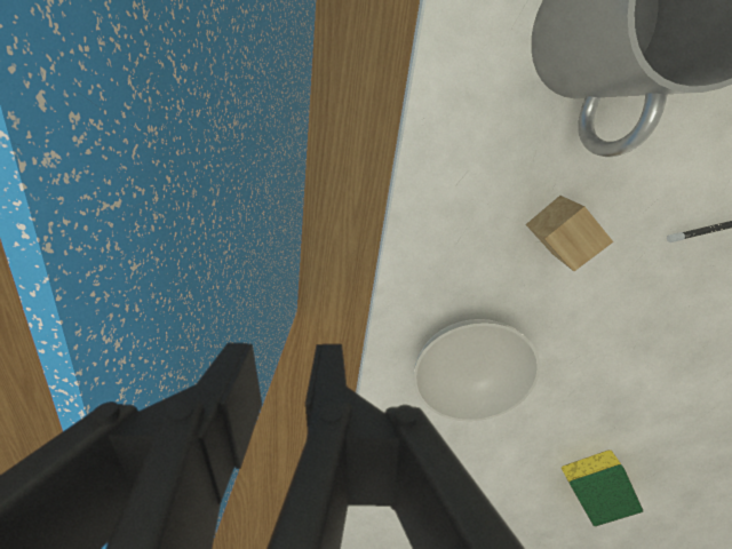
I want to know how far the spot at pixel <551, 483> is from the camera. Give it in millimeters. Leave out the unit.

473

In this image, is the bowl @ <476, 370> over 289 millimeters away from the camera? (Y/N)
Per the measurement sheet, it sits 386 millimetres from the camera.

Y.

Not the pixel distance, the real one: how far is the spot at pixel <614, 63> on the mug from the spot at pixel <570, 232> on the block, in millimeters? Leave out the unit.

127

